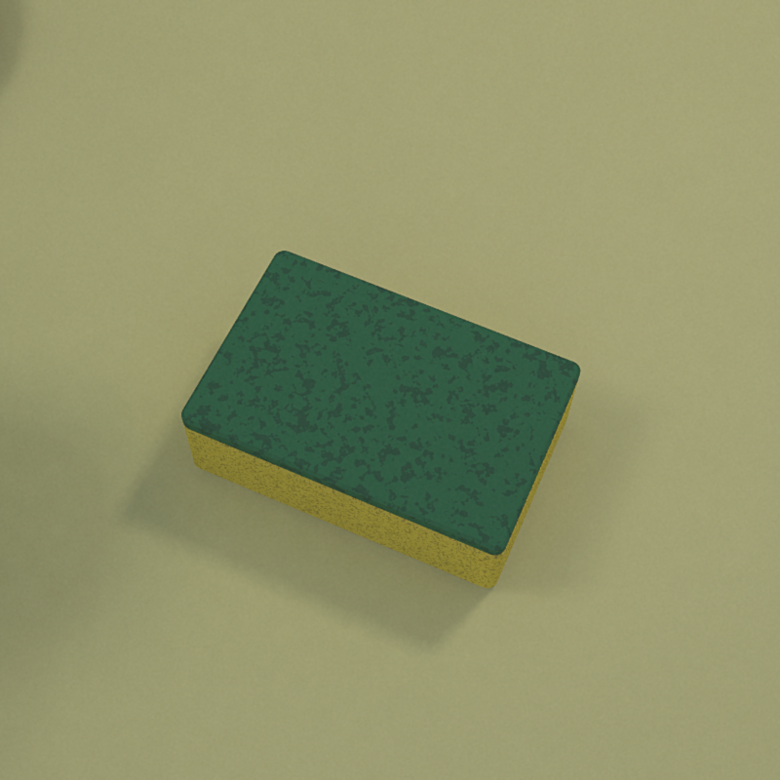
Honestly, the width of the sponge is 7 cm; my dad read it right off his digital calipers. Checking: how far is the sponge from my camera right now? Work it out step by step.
True span = 7.0 cm (your figure)
Edges: (329, 521), (421, 303)
Apparent span = √((421 − 329)² + (521 − 303)²) = 237 px
Focal length ≈ 1300 px
Distance = focal length × true span ÷ apparent span = 1300 × 7.0 ÷ 237 = 38.4 cm
